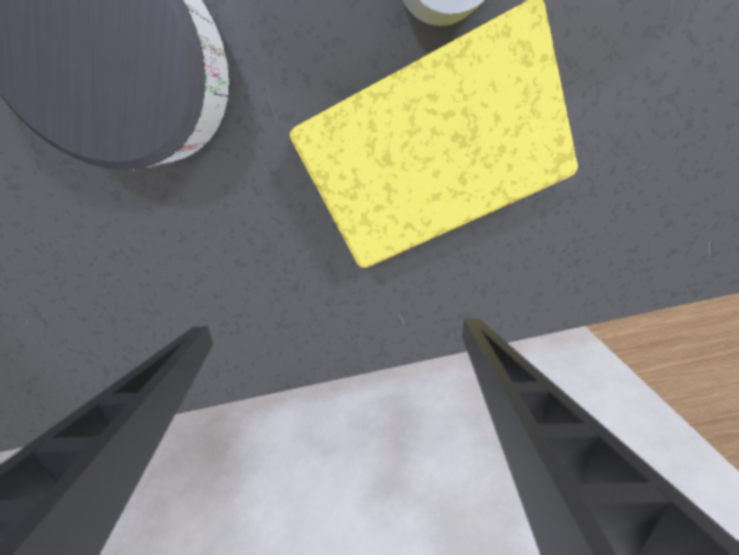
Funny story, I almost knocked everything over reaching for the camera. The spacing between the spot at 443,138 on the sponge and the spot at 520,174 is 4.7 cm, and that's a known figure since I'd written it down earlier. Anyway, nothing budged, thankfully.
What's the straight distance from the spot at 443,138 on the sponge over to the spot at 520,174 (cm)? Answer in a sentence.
I get 4.7 cm.

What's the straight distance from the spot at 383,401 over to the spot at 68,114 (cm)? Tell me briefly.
51.3 cm

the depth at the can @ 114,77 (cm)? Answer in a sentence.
The depth is 15.8 cm.

